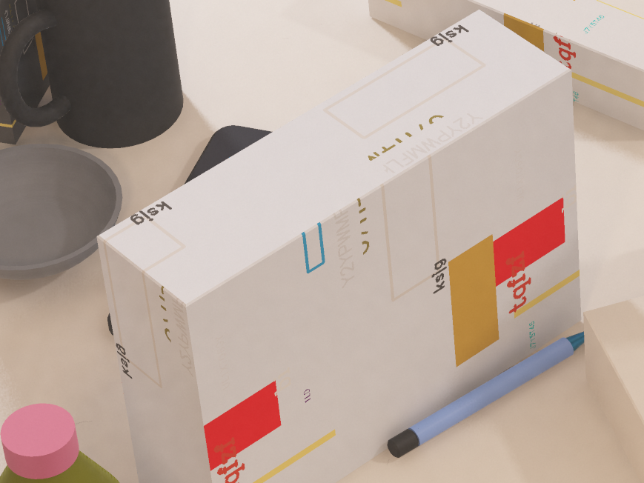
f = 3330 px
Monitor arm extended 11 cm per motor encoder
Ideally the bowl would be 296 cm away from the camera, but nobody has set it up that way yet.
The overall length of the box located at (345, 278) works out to 24 cm.
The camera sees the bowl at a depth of 167 cm.
